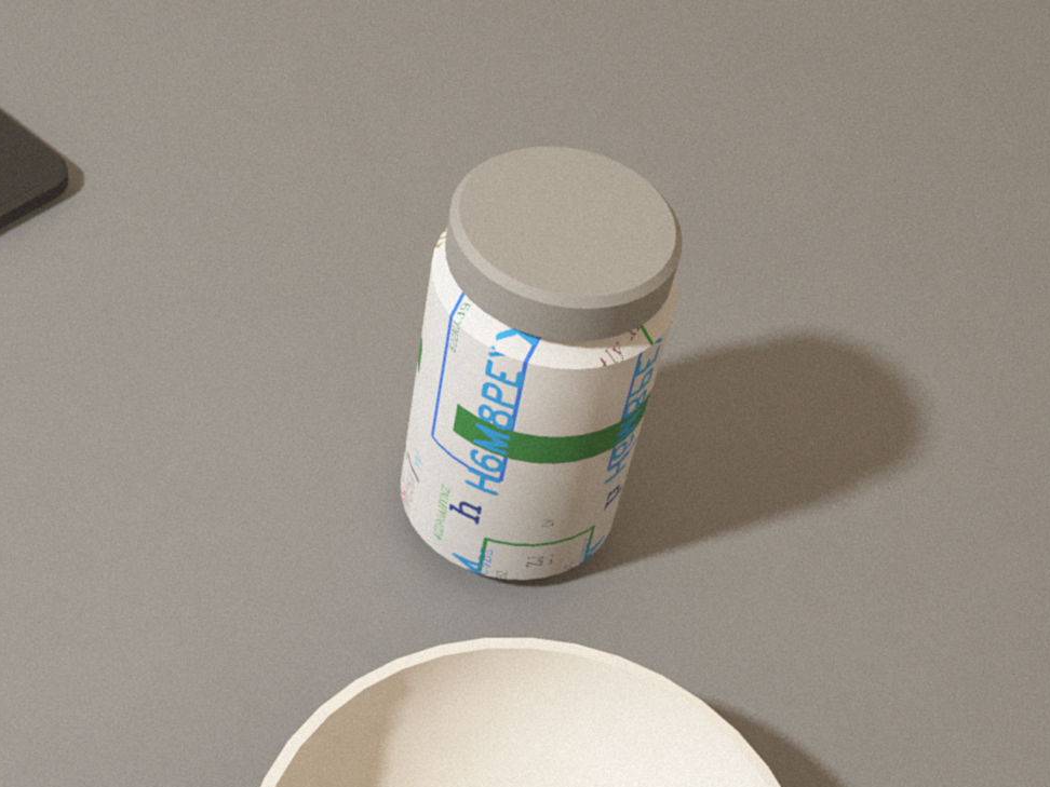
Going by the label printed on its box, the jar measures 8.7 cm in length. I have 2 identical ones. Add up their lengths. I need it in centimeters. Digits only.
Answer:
17.4
